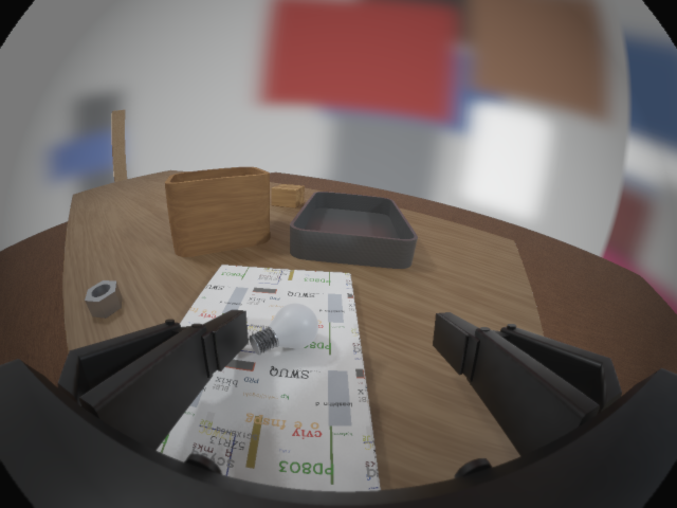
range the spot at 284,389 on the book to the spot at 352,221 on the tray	304 mm.
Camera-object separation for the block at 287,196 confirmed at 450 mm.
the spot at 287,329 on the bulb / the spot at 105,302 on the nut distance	167 mm.
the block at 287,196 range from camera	450 mm.
